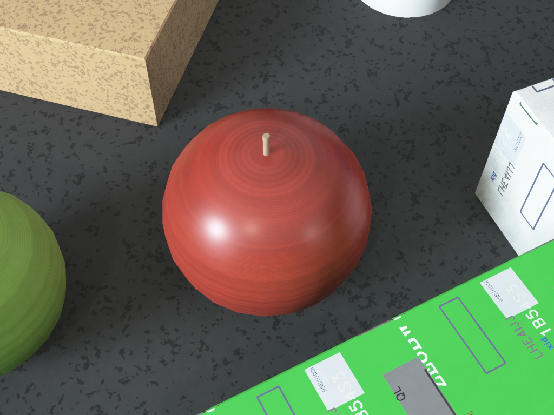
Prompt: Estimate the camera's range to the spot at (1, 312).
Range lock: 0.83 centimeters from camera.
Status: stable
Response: It looks closer to 27.6 centimeters, so I'd double-check that 0.83 centimeters.

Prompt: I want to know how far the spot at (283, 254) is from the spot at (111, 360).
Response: 9.5 centimeters

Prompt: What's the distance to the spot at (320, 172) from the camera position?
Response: 28.8 centimeters

